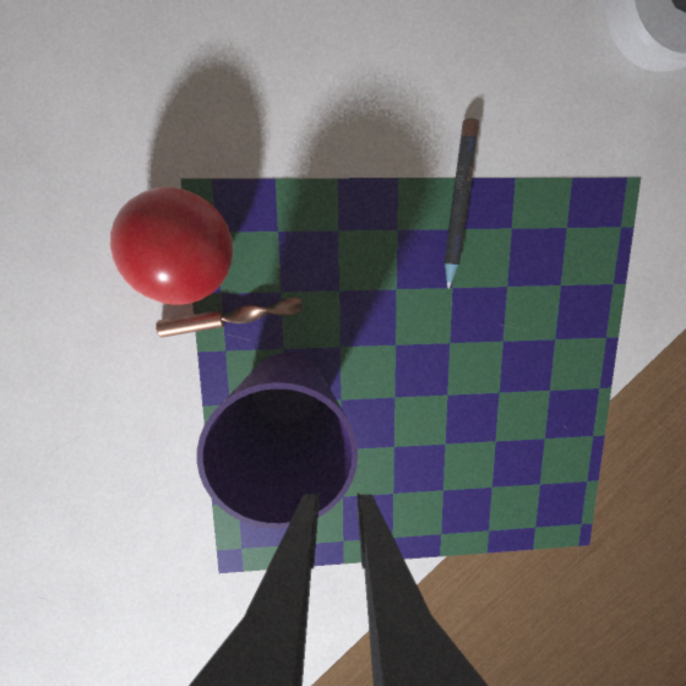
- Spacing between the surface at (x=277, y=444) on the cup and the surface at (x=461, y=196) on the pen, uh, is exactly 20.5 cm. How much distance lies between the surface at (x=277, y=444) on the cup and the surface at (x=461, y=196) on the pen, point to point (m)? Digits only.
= 0.205
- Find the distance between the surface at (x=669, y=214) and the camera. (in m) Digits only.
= 0.307
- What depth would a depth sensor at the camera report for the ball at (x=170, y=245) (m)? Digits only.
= 0.219
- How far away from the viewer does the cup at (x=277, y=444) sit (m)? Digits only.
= 0.288
